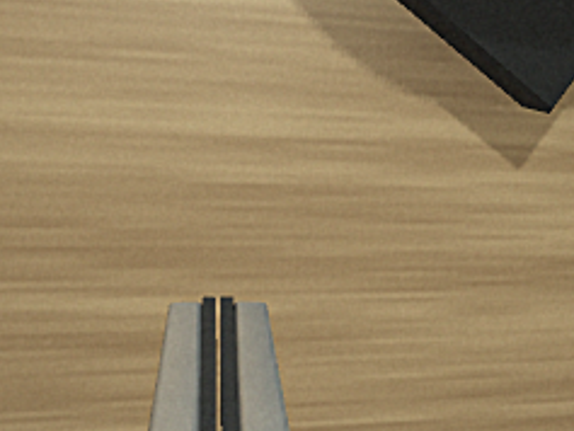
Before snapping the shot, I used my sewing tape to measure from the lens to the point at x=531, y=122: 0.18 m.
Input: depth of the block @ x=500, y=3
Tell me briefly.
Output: 0.158 m from the camera.
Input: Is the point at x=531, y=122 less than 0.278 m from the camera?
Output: yes
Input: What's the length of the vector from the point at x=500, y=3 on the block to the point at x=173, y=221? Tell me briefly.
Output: Straight line: 0.074 m.
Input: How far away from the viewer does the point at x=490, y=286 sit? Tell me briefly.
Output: 0.188 m from the camera.
